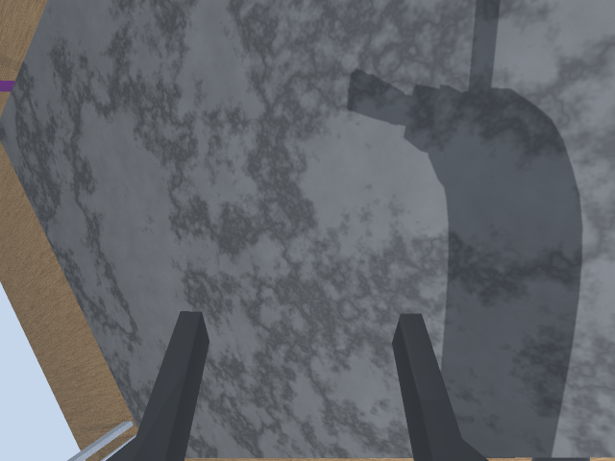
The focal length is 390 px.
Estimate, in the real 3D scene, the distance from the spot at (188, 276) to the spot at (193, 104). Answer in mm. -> About 294 mm.
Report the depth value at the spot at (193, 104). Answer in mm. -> 573 mm.
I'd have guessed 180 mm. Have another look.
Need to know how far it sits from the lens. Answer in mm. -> Close to 573 mm.
